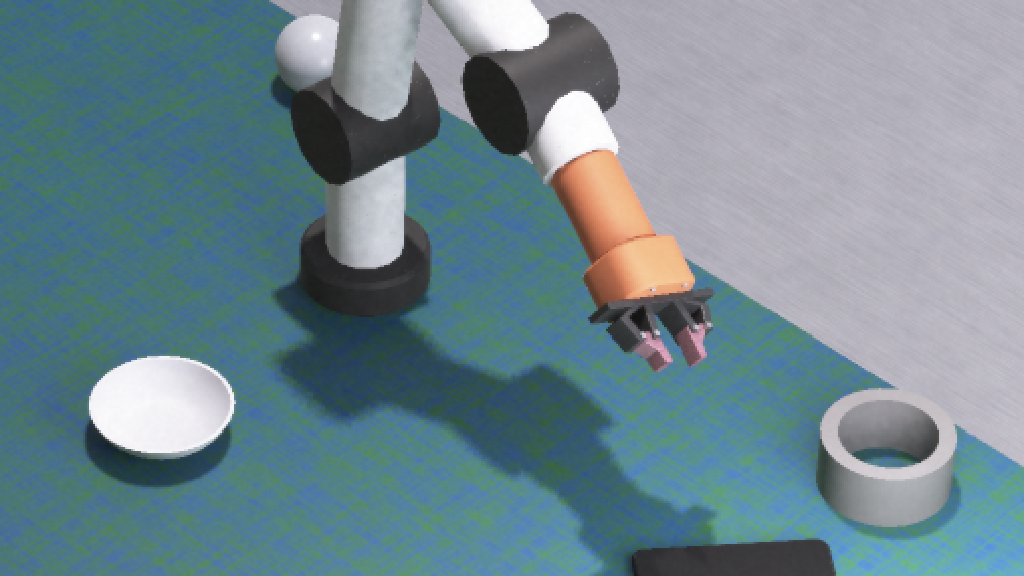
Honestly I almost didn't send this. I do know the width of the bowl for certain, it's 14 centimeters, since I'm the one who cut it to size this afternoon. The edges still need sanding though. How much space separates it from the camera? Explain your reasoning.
True size = 14.0 cm (as stated)
Edges: (89, 407), (233, 407)
Apparent size = 233 − 89 = 144 px
Focal length ≈ 4490 px
Depth = focal length × true size ÷ apparent size = 4490 × 14.0 ÷ 144 = 436.5 cm
